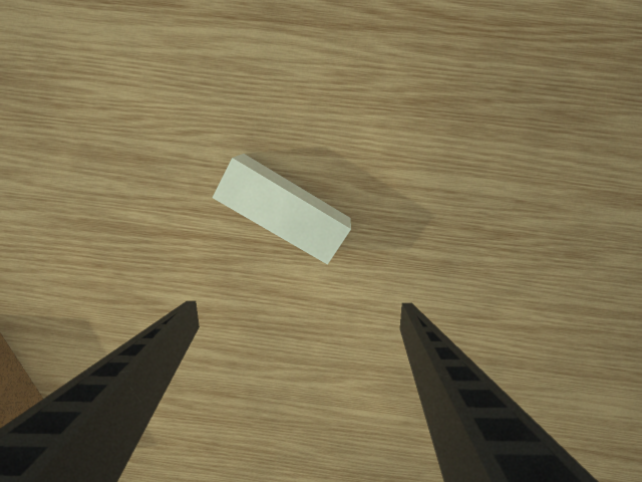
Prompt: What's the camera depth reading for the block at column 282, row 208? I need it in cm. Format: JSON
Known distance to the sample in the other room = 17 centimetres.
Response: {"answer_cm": 18.7}

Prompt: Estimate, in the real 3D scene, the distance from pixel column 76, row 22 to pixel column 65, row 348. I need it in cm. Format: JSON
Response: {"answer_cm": 21.2}

